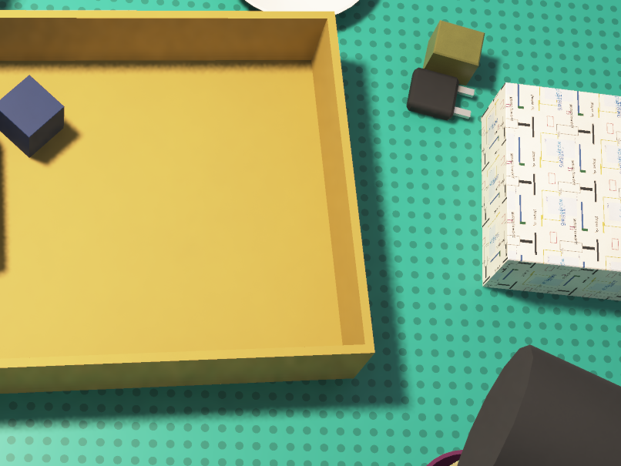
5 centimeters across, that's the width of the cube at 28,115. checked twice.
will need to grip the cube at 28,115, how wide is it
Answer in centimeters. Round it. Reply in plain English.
5 centimeters wide.
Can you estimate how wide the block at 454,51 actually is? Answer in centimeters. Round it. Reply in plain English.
5 centimeters
